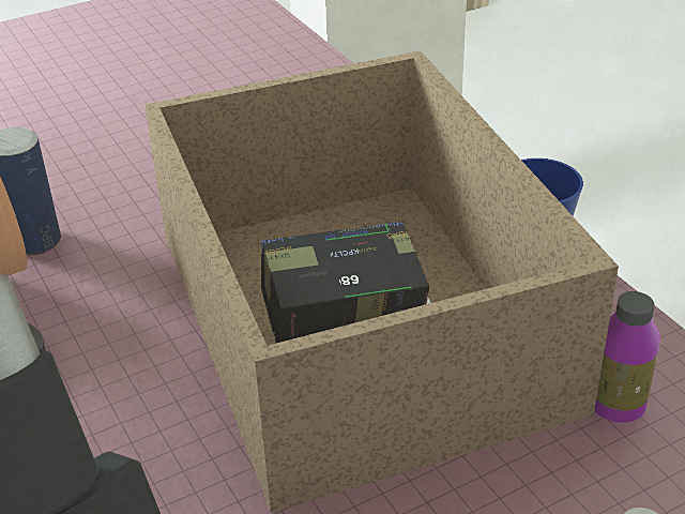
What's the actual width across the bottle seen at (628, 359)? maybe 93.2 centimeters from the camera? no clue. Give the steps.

Distance ≈ 90.5 cm
Edges: (604, 352), (655, 361)
Size in the image = √((655 - 604)² + (361 - 352)²) = 52 px
Focal length ≈ 1070 px
True size = distance · size in the image / focal length = 90.5 · 52 / 1070 = 4.4 cm
